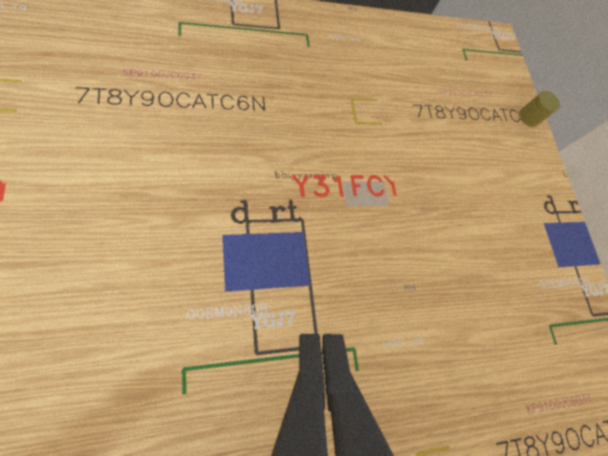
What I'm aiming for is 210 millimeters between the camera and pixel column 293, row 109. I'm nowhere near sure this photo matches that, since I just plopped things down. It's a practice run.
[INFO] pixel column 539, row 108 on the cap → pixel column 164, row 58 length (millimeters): 301
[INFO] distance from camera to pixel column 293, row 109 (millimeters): 288
